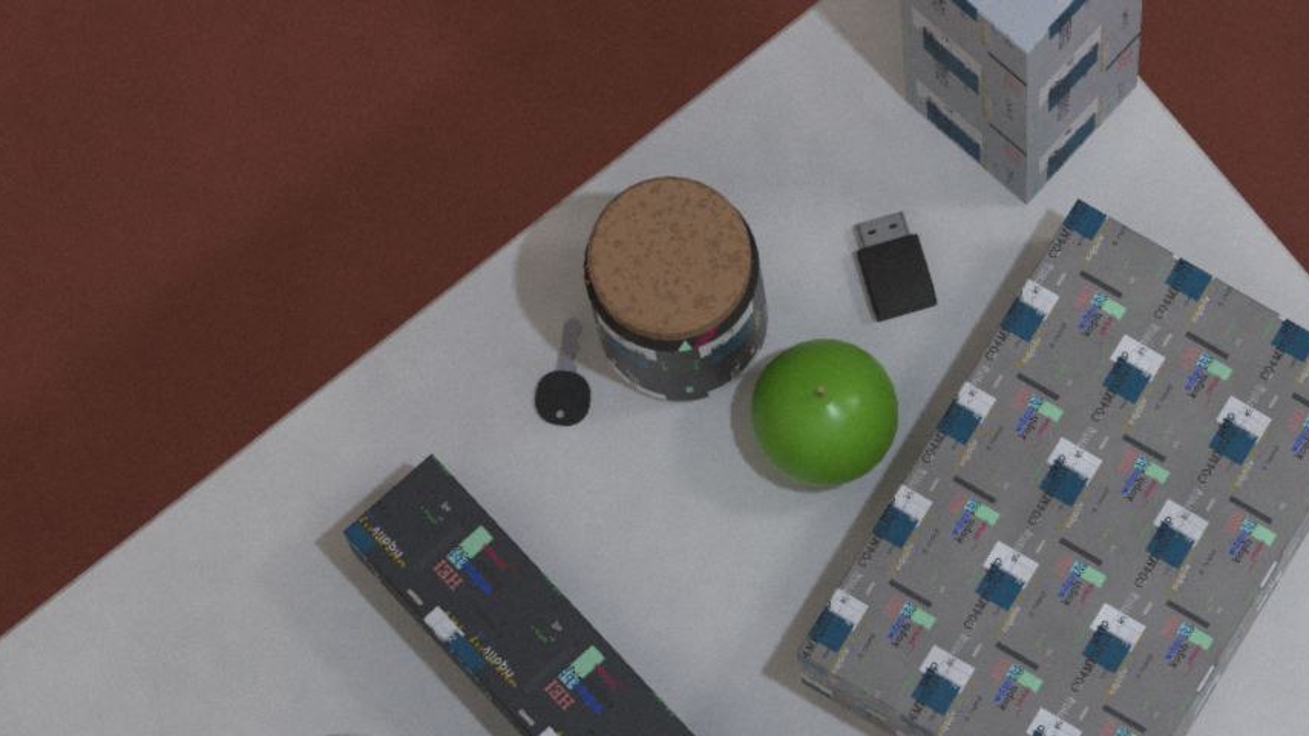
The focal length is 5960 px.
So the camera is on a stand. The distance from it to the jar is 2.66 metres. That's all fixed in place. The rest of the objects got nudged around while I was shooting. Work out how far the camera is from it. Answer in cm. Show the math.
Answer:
Distance = 266.0 cm (given)
No estimate is needed, so the answer is 266.0 cm.
